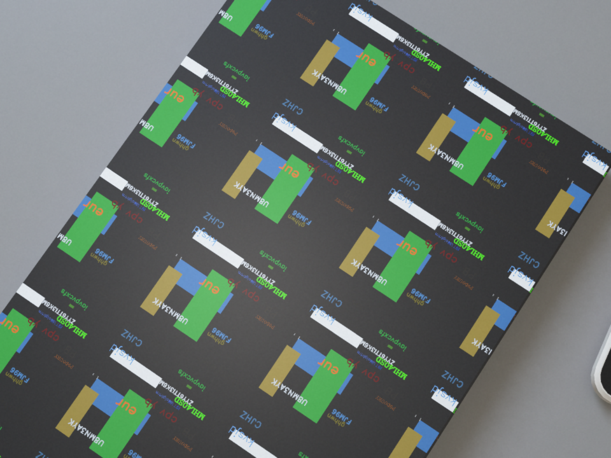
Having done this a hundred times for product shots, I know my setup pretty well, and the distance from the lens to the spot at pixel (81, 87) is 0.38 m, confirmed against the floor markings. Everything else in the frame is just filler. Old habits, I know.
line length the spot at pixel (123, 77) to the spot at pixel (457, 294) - 0.14 m
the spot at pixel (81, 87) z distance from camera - 0.38 m
